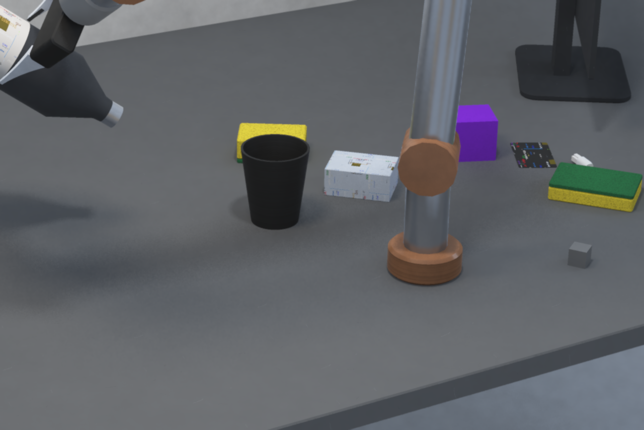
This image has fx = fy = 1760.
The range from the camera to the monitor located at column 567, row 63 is 274 cm.
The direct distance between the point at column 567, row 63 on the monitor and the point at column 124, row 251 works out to 87 cm.
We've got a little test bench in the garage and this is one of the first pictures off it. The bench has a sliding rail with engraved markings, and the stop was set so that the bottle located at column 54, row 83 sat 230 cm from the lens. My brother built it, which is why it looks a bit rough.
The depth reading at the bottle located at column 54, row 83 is 230 cm.
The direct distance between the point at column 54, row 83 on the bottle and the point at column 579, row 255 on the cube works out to 74 cm.
